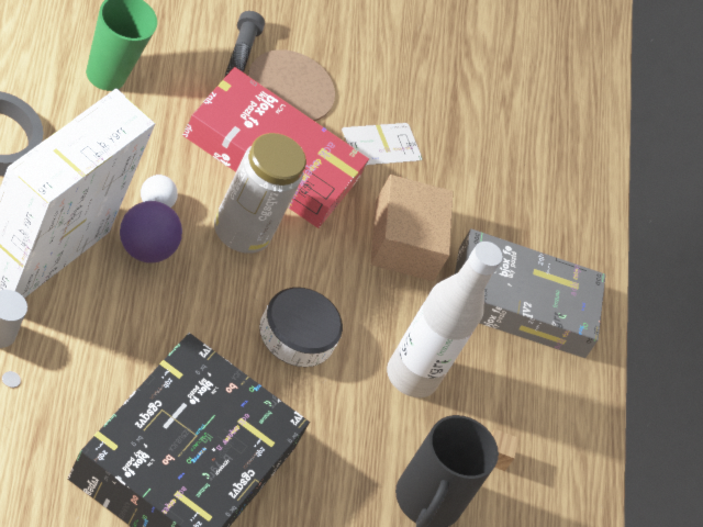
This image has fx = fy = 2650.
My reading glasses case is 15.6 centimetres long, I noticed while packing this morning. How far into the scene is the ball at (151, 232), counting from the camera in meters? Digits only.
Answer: 2.8
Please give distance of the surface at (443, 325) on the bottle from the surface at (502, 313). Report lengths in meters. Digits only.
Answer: 0.18
